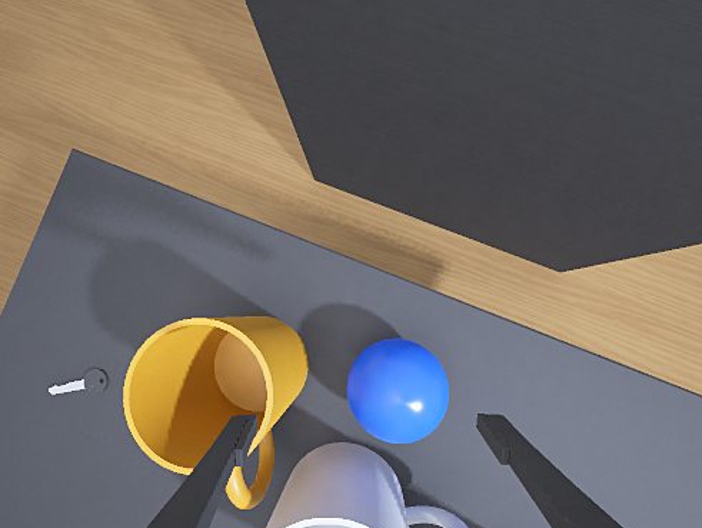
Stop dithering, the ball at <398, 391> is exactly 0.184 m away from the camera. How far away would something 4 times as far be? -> 0.736 m.
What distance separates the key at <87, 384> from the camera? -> Roughly 0.254 m.
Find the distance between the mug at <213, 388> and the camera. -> Roughly 0.24 m.
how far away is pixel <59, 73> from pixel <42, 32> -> Roughly 0.162 m.
